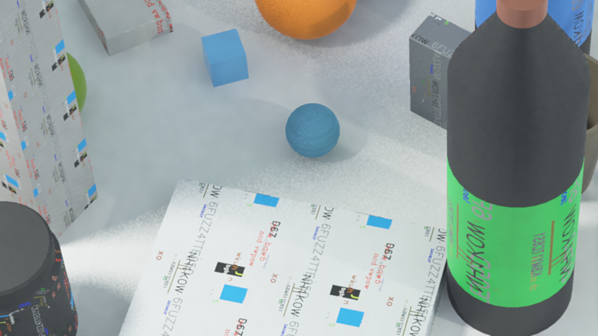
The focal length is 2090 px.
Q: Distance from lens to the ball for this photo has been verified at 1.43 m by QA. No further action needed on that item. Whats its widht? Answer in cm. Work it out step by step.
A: Depth ≈ 143.0 cm, as given
Edges: (285, 130), (339, 130)
Size in the image = 339 − 285 = 54 px
Real size = depth × size in the image ÷ focal length = 143.0 × 54 ÷ 2090 = 3.7 cm
